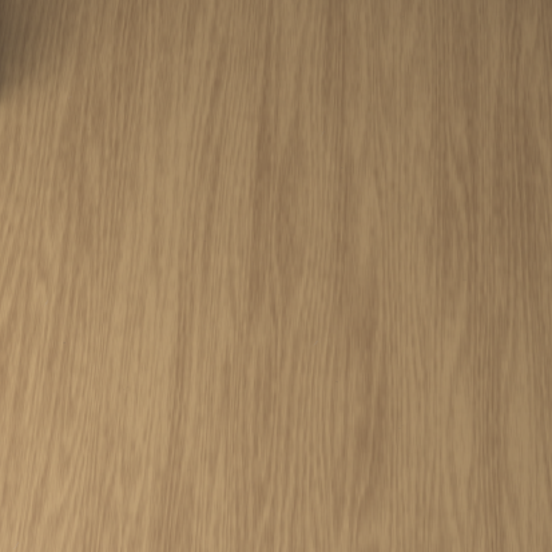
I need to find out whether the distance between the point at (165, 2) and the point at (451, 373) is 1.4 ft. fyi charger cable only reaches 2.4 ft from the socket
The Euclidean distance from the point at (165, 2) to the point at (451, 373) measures 1.6 ft.
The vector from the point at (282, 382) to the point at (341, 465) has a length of 0.3 ft.
